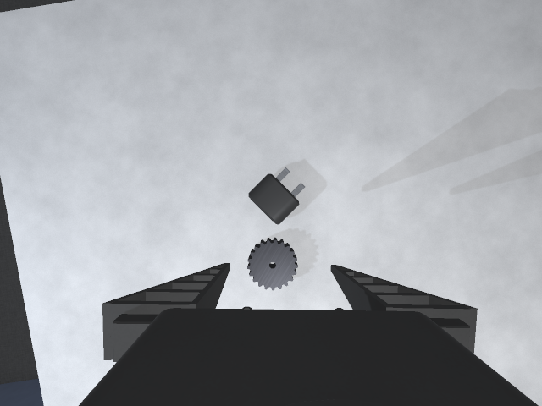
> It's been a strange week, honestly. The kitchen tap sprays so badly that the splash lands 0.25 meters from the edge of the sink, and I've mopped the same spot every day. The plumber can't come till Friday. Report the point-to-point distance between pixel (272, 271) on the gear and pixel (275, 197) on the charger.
Approx. 0.076 meters
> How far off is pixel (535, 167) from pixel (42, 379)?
Approx. 0.589 meters
